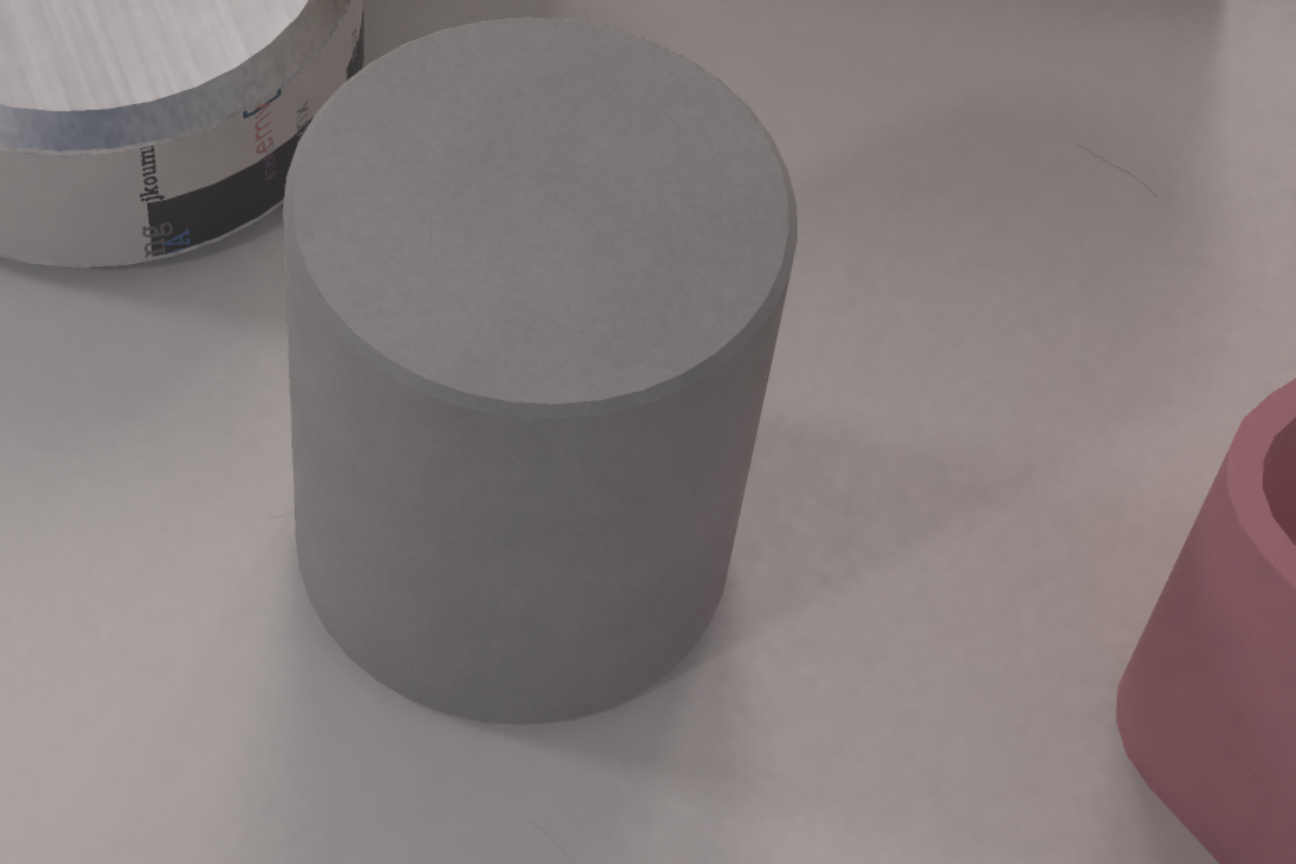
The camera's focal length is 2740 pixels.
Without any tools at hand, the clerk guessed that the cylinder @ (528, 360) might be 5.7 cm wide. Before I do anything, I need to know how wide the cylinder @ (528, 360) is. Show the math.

Distance from the camera ~ 33.8 cm
Endpoints: (289, 371), (768, 371)
Apparent span = 768 - 289 = 479 px
Actual span = distance from the camera * apparent span / focal length = 33.8 * 479 / 2740 = 5.9 cm
